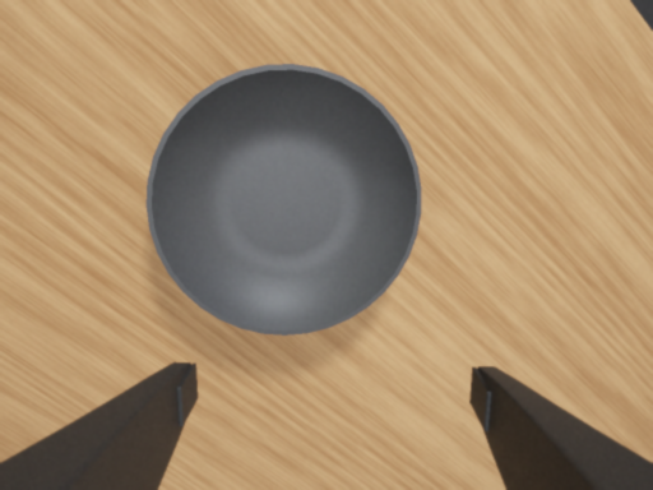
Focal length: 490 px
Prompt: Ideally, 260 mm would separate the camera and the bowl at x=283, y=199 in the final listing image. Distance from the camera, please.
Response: 312 mm

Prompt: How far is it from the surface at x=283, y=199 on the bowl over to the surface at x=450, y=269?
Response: 127 mm

